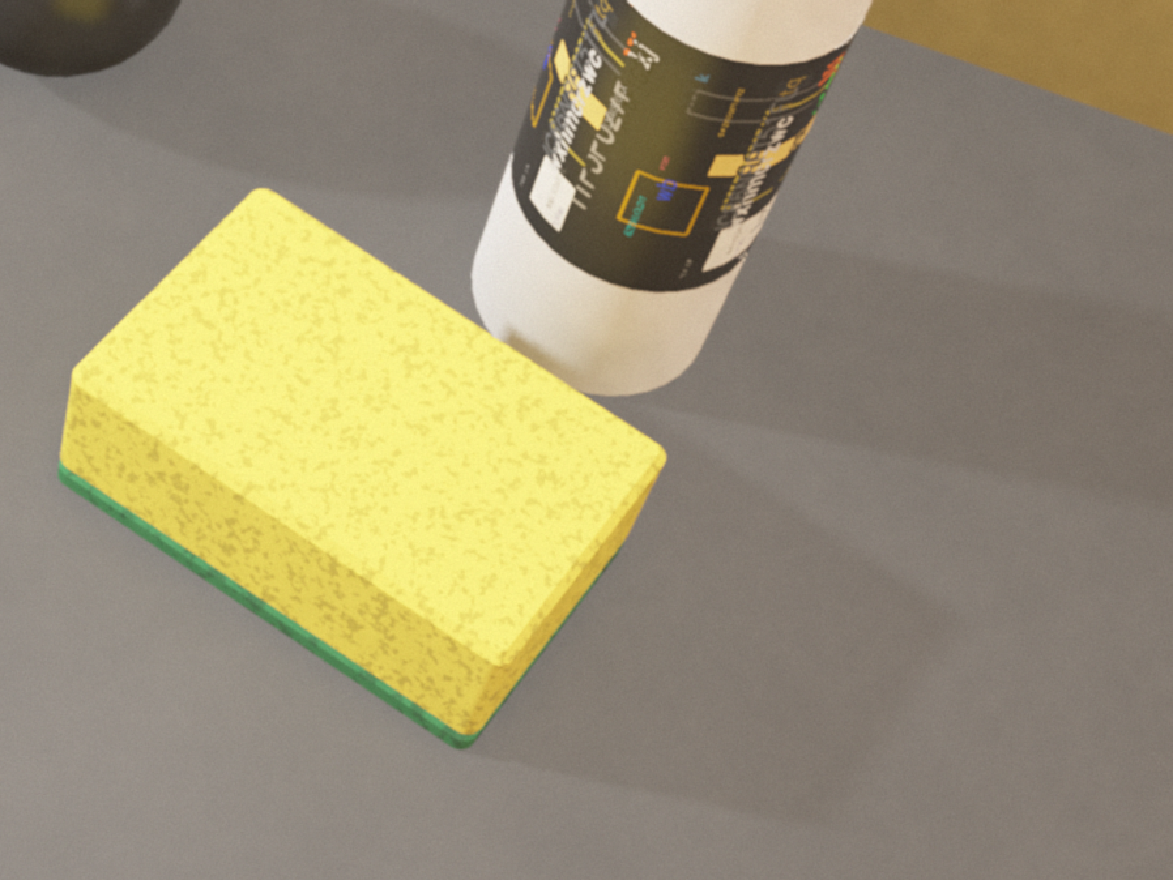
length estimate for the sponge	0.115 m
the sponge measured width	0.08 m
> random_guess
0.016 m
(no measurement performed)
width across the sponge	0.08 m
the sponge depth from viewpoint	0.532 m
